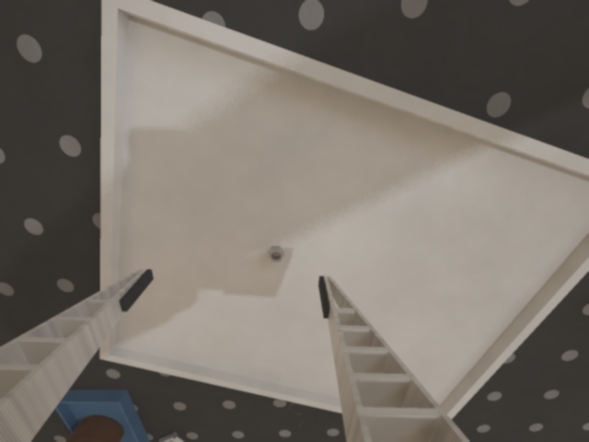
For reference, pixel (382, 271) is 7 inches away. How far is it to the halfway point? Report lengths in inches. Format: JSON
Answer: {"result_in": 3.5}
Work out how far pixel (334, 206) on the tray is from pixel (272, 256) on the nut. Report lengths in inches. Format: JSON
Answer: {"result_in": 2.1}
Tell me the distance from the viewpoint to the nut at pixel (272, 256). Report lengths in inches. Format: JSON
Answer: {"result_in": 6.8}
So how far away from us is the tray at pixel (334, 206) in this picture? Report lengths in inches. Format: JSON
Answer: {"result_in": 6.3}
